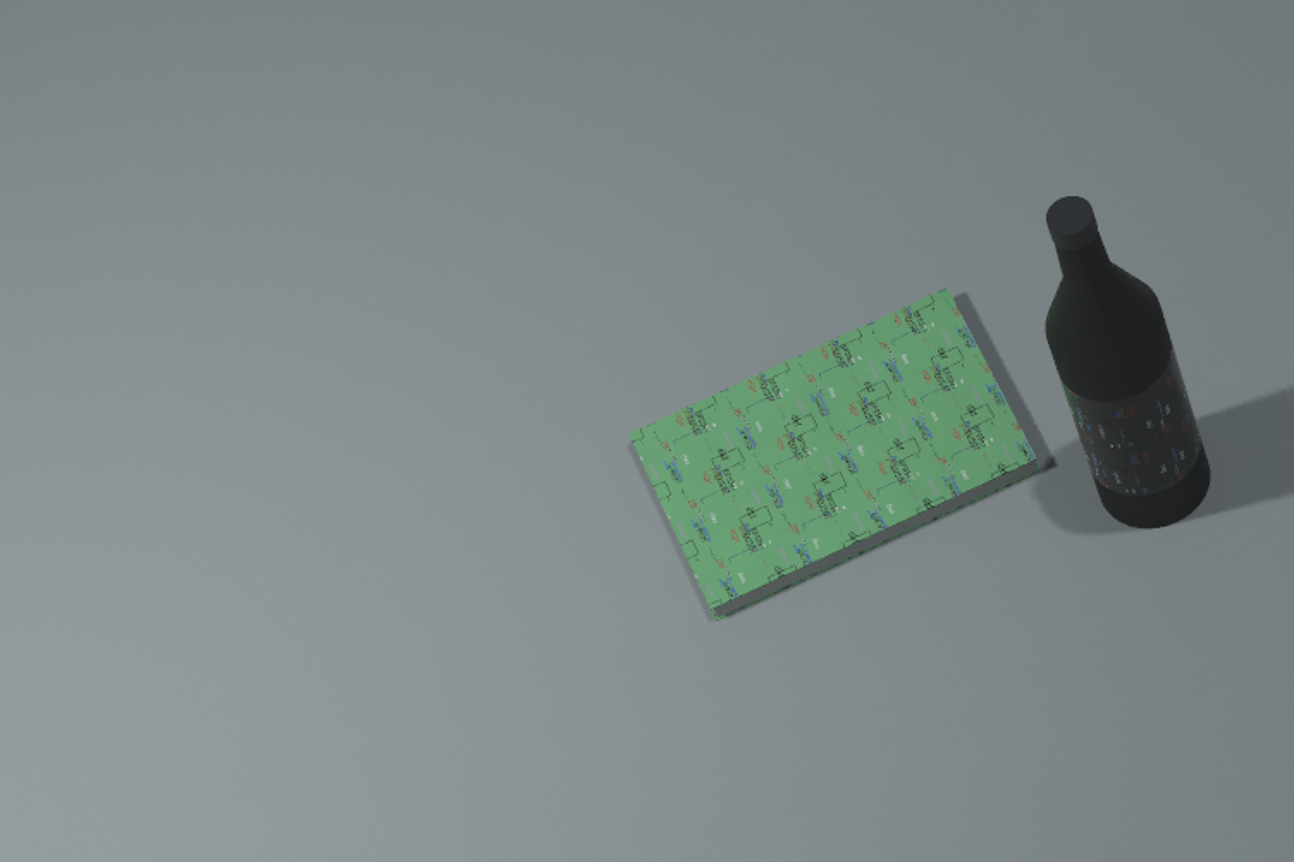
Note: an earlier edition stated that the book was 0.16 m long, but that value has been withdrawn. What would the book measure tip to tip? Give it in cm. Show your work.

Depth: about 379.6 cm
Opposite edges: (673, 526), (993, 379)
Size in the image = sqrt((993 - 673)^2 + (526 - 379)^2) = 352 px
Focal length: about 5600 px
Physical size = depth * size in the image / focal length = 379.6 * 352 / 5600 = 23.9 cm
